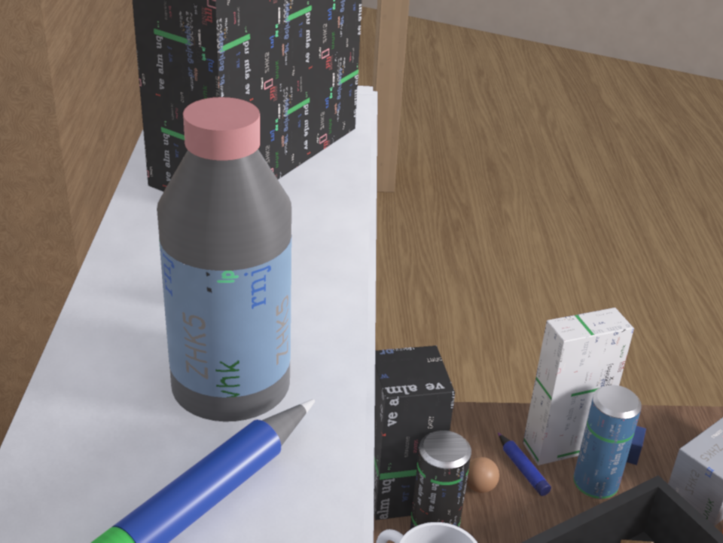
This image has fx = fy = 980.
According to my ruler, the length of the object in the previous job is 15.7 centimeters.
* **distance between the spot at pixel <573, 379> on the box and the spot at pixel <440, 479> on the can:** 21.2 centimeters
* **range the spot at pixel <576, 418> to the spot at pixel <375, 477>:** 25.2 centimeters
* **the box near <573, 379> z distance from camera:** 109 centimeters
